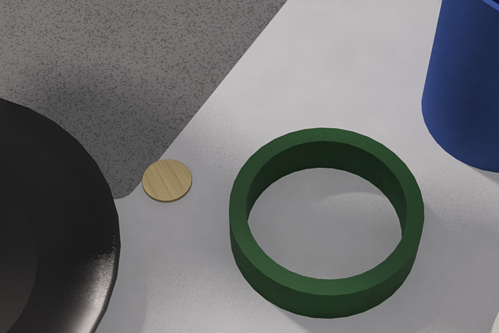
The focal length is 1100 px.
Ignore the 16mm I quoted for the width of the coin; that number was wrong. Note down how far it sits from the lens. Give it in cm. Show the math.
Actual size ~ 2.5 cm
Opposite edges: (142, 181), (191, 181)
Apparent size = 191 - 142 = 49 px
Depth = focal length * actual size / apparent size = 1100 * 2.5 / 49 = 56.1 cm
